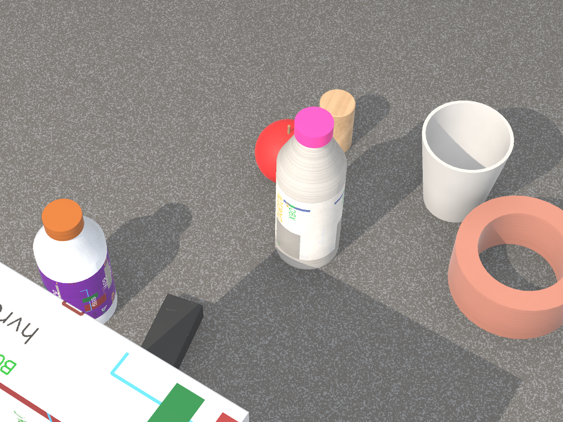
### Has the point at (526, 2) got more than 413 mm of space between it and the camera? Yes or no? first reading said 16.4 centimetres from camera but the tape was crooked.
yes

